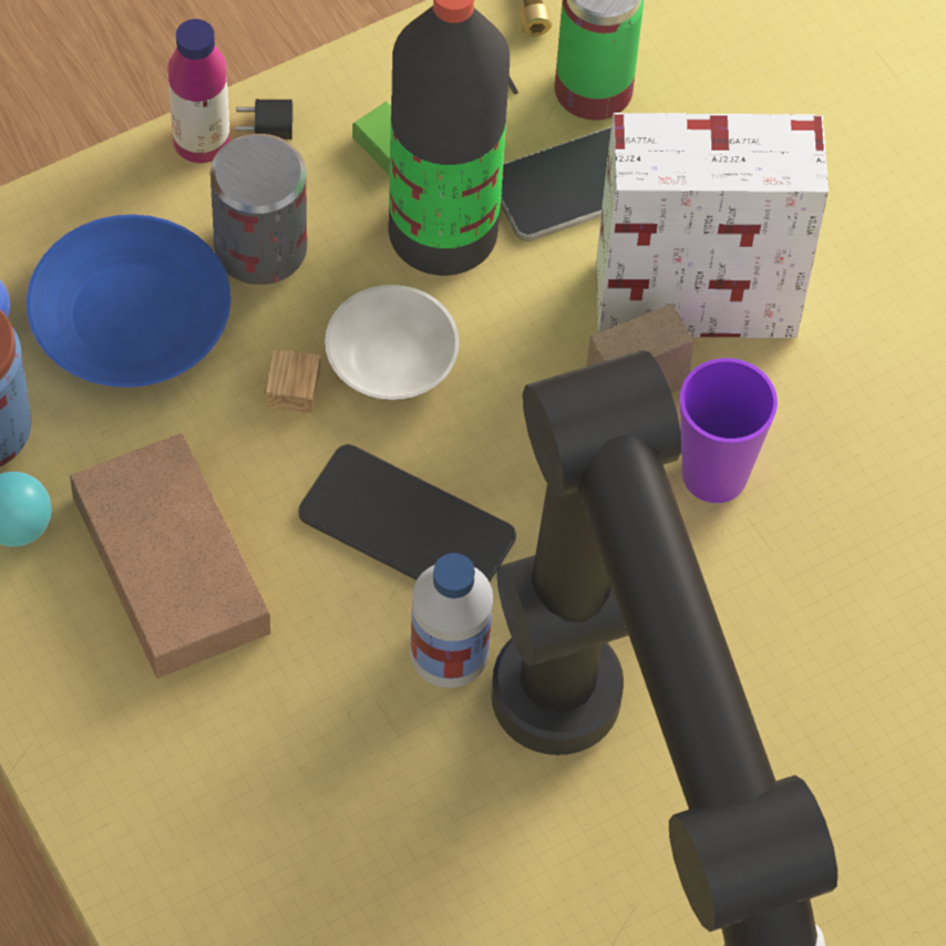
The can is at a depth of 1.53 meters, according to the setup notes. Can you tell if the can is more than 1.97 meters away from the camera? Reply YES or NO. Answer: NO
